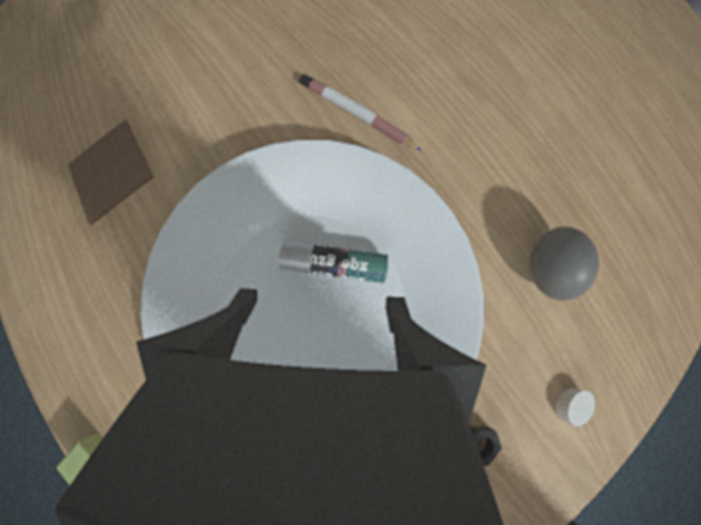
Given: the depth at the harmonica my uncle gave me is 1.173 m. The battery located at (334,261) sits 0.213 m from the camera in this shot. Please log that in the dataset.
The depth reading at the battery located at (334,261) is 0.213 m.
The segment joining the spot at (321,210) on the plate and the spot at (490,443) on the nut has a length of 0.197 m.
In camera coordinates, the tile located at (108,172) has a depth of 0.231 m.
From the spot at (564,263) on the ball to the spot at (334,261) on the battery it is 0.143 m.
